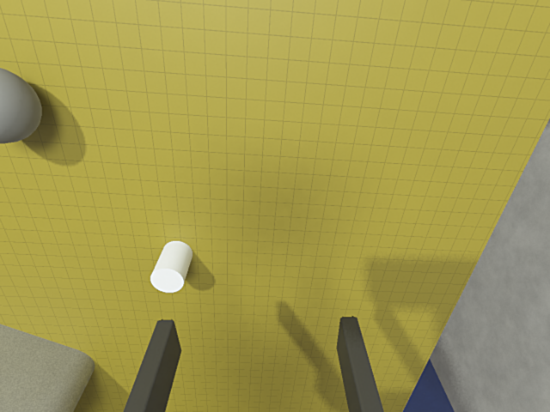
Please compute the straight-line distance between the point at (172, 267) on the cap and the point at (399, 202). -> 14.3 centimeters
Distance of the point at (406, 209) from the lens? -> 20.1 centimeters
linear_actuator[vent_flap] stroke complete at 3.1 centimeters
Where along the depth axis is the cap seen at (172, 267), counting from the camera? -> 19 centimeters
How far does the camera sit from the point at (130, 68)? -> 15.8 centimeters
